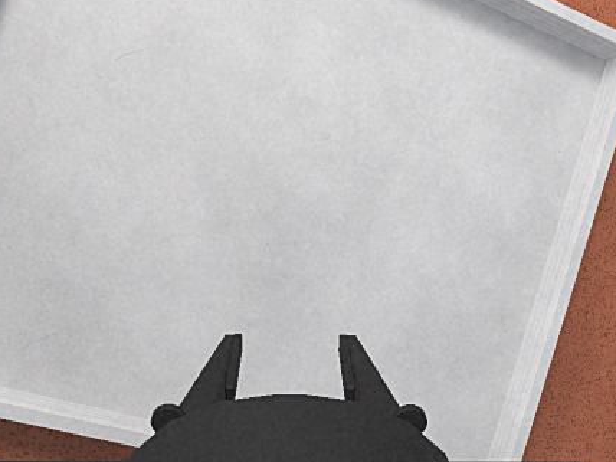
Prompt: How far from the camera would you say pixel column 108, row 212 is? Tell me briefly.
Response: About 22.8 centimetres.

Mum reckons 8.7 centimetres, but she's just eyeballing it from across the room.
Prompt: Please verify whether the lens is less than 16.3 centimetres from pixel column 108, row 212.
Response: no

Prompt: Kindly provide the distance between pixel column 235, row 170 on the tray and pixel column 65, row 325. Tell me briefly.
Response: About 9.6 centimetres, straight-line.

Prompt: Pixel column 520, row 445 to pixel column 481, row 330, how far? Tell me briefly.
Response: Around 5.6 centimetres.

